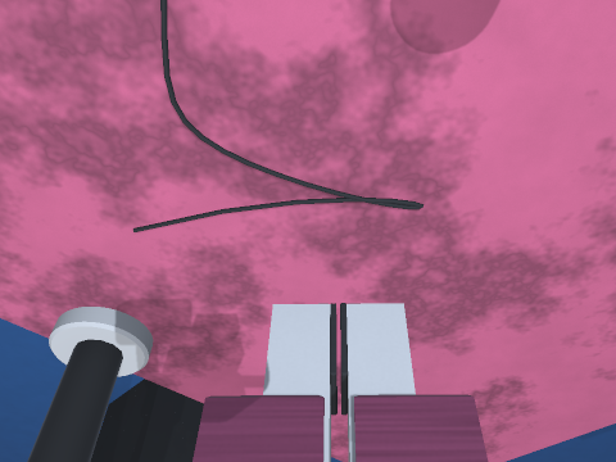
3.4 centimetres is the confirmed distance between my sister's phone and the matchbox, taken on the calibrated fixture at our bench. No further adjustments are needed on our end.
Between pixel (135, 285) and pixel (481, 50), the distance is 33 centimetres.
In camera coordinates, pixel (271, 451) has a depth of 9 centimetres.
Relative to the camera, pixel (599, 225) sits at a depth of 39 centimetres.
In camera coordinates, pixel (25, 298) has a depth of 47 centimetres.
